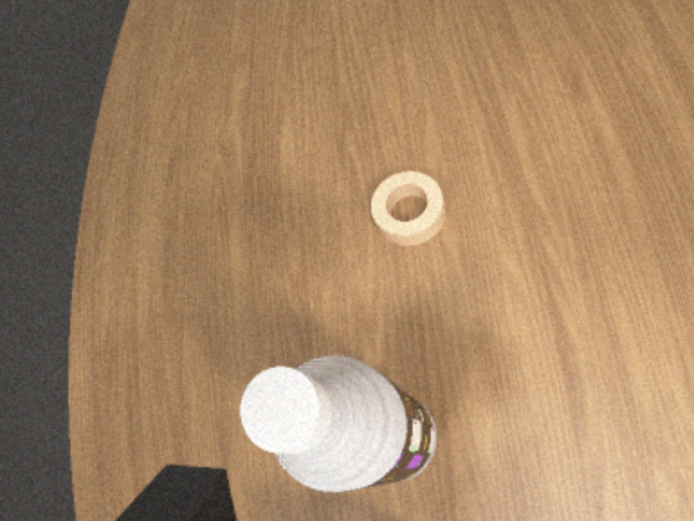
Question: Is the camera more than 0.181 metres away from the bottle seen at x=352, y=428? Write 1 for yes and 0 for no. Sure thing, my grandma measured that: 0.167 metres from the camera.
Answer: 0

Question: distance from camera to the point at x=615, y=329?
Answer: ~0.276 metres

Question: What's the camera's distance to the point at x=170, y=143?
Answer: ~0.434 metres

